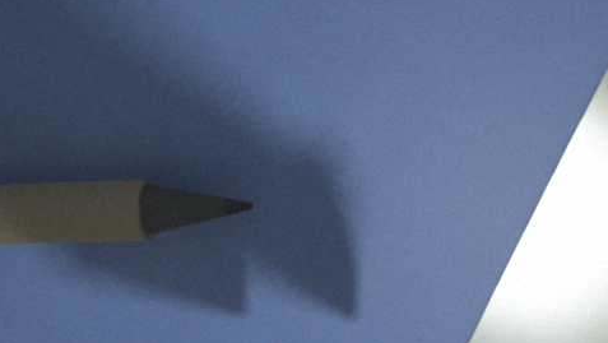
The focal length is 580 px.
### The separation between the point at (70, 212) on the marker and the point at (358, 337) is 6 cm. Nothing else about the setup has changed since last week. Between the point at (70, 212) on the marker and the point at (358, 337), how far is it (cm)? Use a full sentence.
The point at (70, 212) on the marker and the point at (358, 337) are 6 cm apart.

